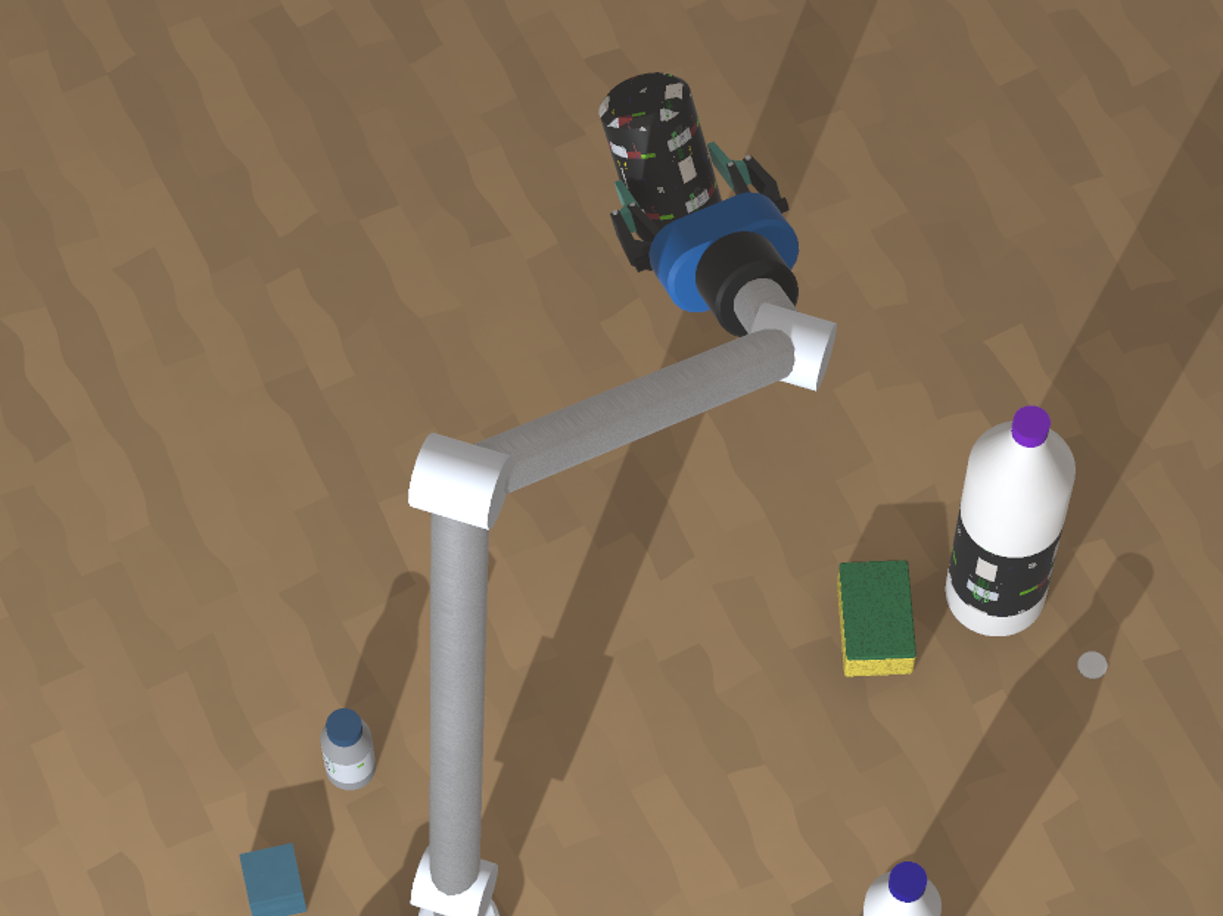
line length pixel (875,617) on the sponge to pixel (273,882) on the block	0.57 meters
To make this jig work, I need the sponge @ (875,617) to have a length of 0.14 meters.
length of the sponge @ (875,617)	0.1 meters
